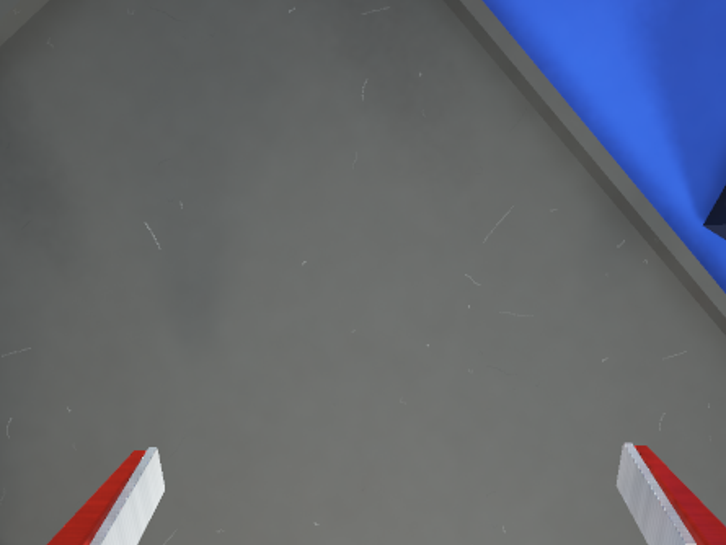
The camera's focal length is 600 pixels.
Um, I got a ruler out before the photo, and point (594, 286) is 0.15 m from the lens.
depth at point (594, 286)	0.15 m
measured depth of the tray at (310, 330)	0.145 m
